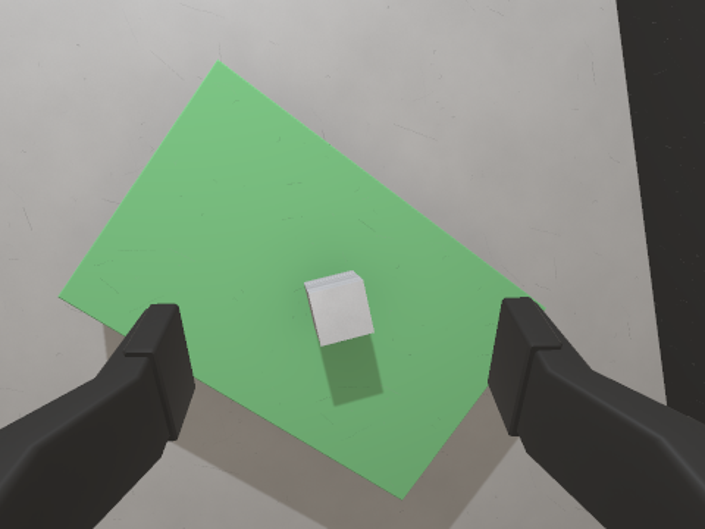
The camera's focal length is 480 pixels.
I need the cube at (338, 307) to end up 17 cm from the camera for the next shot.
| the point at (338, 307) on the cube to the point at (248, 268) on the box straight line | 5 cm |
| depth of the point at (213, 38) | 28 cm |
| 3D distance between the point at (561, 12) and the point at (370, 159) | 15 cm |
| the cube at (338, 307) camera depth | 23 cm |
